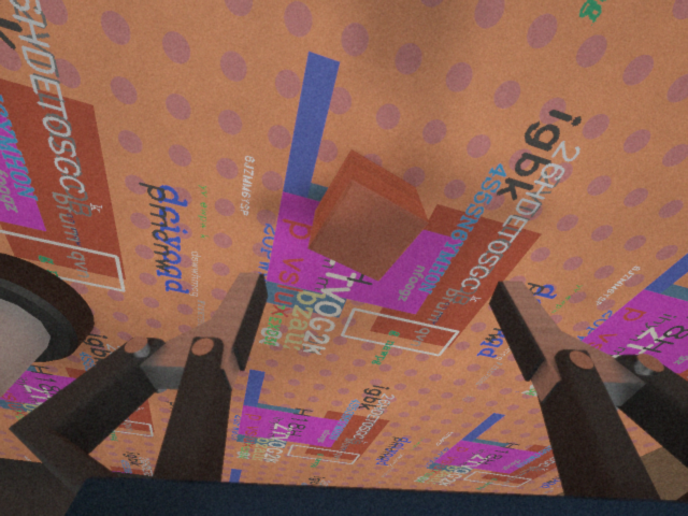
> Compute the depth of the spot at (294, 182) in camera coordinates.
158 millimetres
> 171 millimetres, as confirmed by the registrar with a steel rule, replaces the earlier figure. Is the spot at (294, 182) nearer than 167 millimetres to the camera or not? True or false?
false
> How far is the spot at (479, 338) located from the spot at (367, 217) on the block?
171 millimetres
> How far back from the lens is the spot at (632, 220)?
181 millimetres
